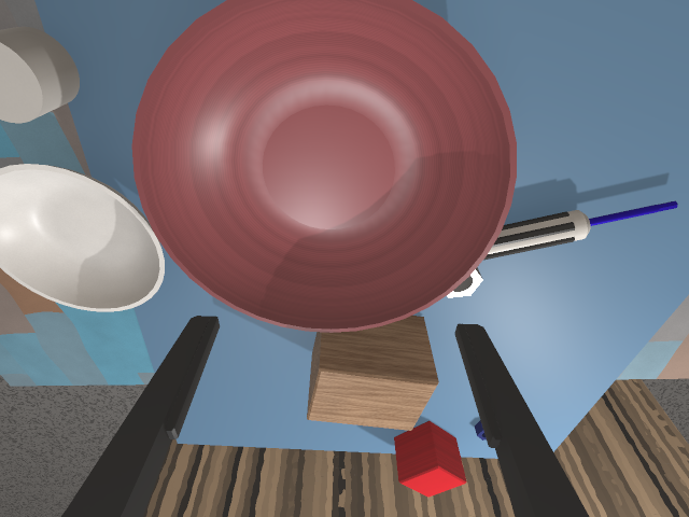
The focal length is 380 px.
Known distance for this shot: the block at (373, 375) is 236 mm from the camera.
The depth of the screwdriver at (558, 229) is 221 mm.
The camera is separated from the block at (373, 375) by 236 mm.
